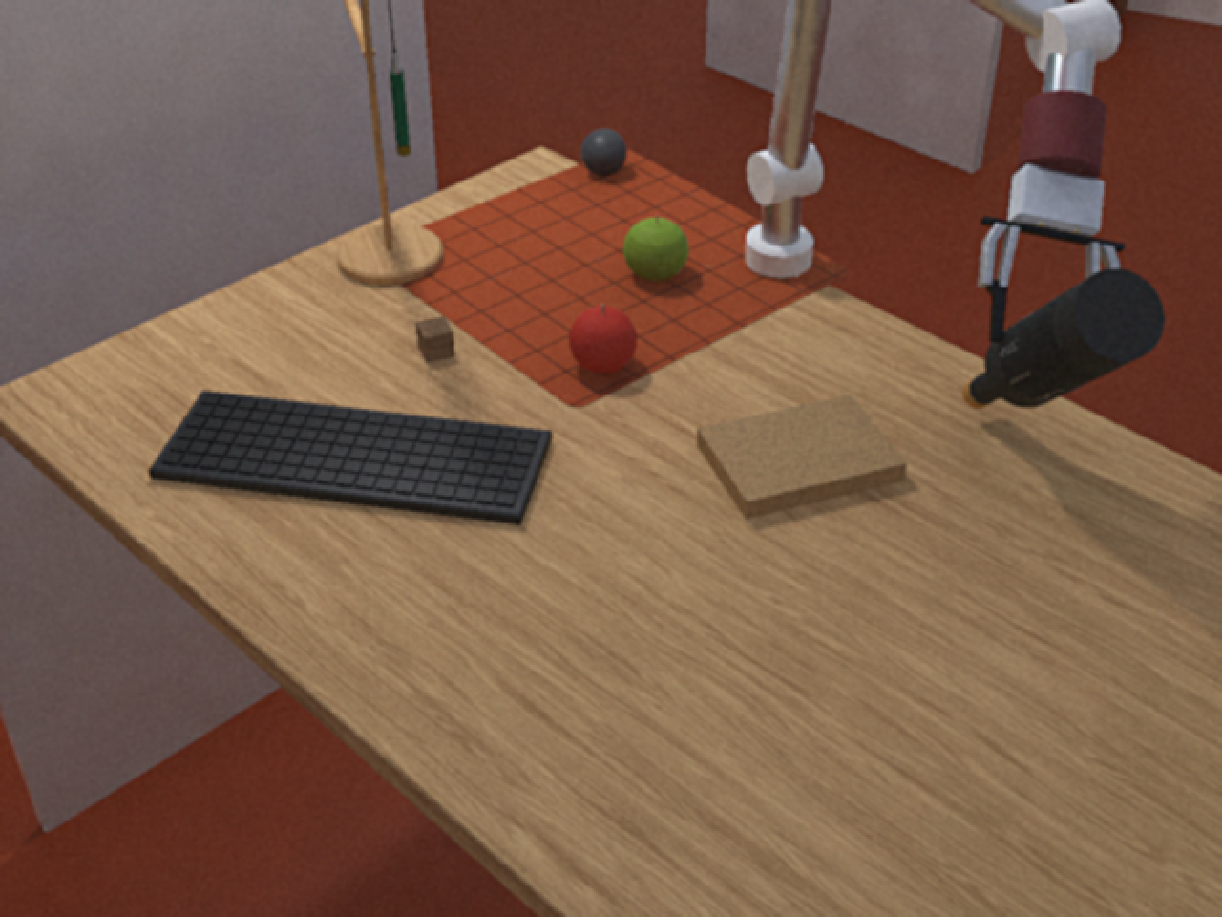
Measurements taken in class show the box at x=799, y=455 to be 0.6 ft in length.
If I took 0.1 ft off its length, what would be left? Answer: 0.5 ft
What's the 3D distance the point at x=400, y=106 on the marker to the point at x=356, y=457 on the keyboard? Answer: Approximately 1.2 ft
